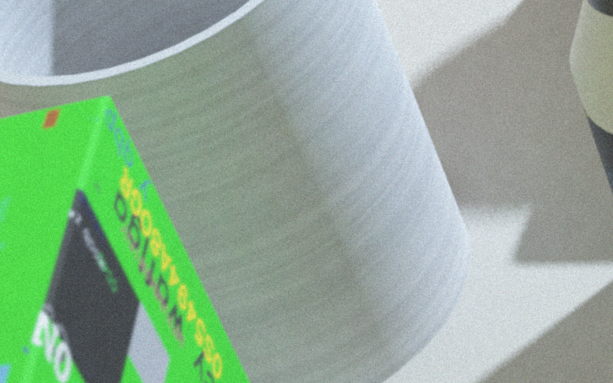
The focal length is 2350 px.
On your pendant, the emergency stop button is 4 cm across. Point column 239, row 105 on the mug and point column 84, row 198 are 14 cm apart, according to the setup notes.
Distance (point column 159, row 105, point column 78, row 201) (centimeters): 14
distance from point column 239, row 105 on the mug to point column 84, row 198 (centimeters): 14
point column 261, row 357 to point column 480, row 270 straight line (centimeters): 5
